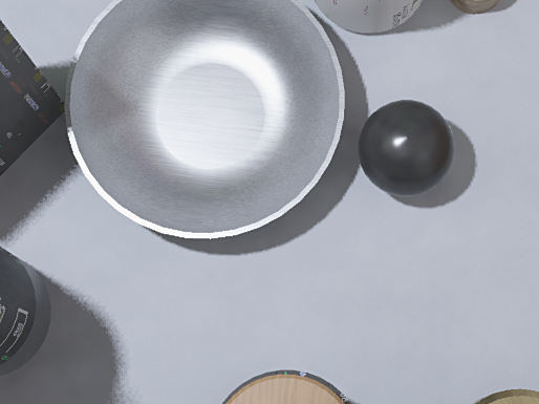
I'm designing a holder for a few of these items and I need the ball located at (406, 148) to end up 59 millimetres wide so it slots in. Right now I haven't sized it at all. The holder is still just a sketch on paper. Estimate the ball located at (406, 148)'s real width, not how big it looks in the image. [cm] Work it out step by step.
Distance: about 73.2 cm
Edge pixels: (358, 147), (454, 147)
Span in the image = 454 - 358 = 96 px
Focal length: about 1270 px
Actual span = distance * span in the image / focal length = 73.2 * 96 / 1270 = 5.5 cm
